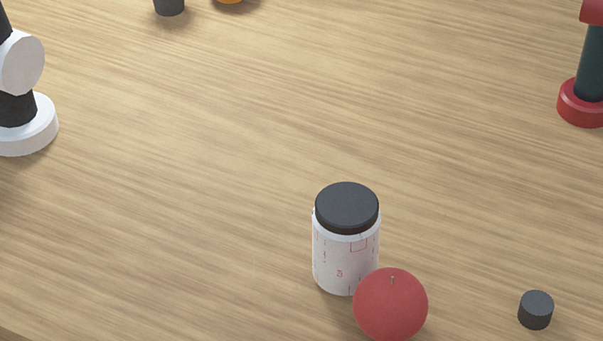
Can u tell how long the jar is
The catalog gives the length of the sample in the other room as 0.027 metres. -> 0.13 metres.
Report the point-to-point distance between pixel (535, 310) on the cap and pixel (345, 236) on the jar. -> 0.221 metres.
